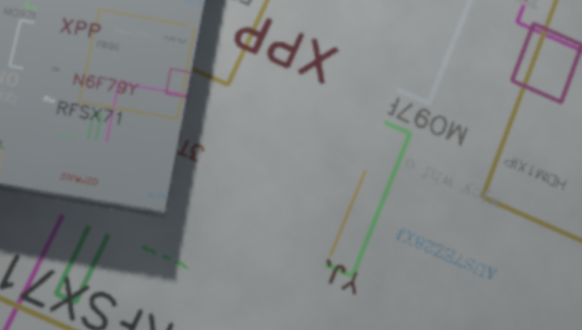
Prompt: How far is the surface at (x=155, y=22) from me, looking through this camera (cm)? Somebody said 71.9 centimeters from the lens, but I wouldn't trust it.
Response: 56.8 centimeters.

